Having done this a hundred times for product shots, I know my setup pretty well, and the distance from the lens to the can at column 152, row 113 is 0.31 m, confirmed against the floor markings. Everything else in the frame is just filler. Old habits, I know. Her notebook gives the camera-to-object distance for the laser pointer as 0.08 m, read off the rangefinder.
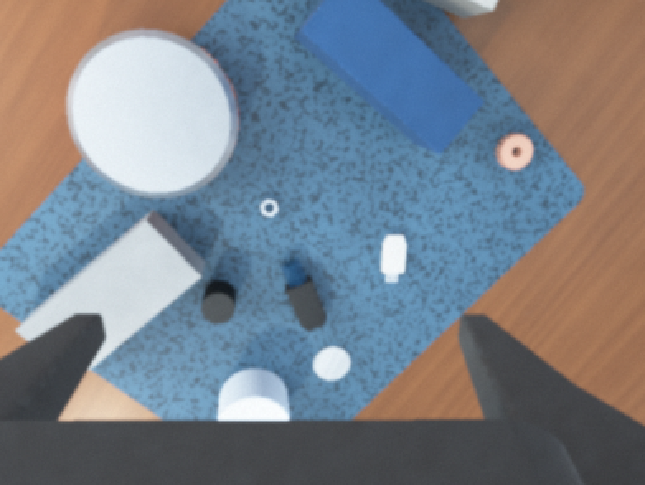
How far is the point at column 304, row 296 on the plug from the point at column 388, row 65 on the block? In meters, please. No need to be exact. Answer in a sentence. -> In the real scene, the point at column 304, row 296 on the plug and the point at column 388, row 65 on the block are separated by 0.16 m, point to point.
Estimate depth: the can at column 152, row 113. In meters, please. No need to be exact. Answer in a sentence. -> The depth of the can at column 152, row 113 is 0.31 m.
